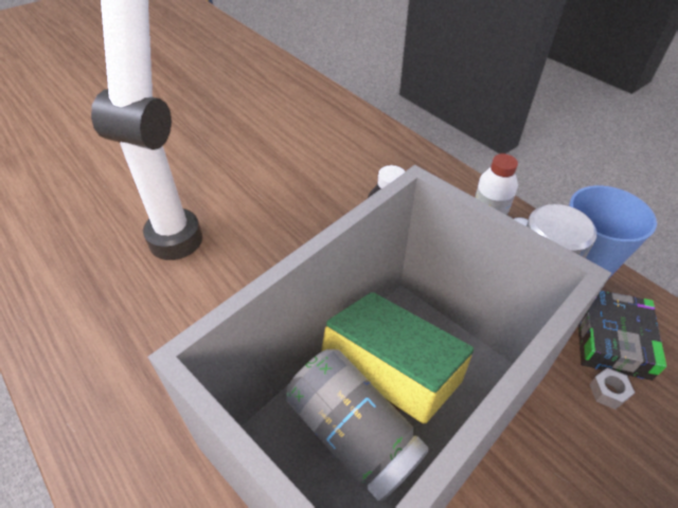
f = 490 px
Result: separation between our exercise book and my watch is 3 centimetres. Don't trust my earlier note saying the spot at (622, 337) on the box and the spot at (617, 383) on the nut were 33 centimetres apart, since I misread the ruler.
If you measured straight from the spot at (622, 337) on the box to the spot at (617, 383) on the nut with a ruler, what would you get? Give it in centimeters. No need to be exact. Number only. 5
